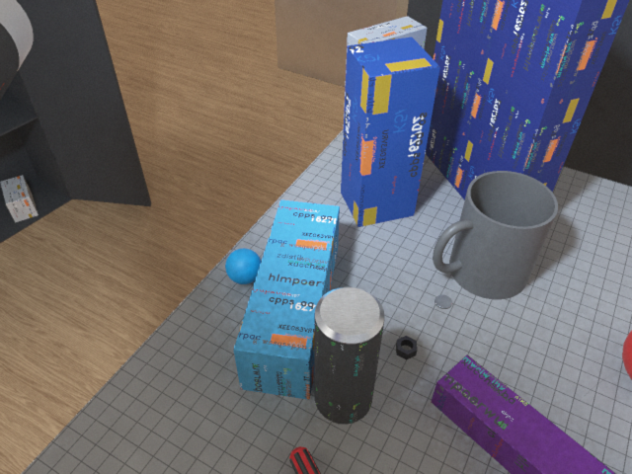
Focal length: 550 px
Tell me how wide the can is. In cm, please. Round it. 5 cm.
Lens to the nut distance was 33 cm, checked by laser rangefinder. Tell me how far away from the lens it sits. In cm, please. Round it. 33 cm.
